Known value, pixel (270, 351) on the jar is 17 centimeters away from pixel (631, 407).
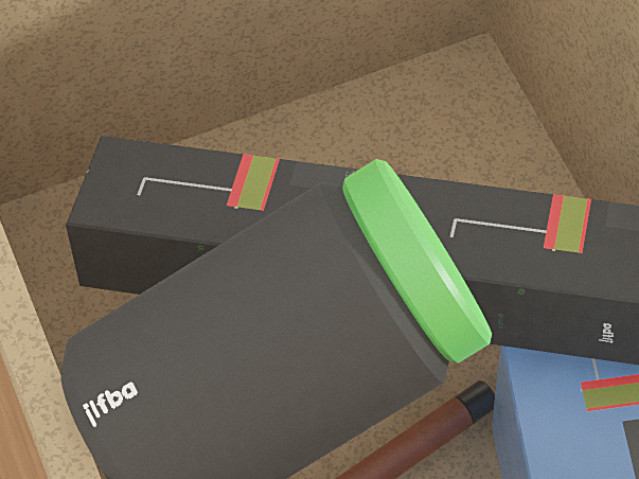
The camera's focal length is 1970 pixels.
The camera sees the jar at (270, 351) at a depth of 55.7 centimeters.
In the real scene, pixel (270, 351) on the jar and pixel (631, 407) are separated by 17 centimeters, point to point.
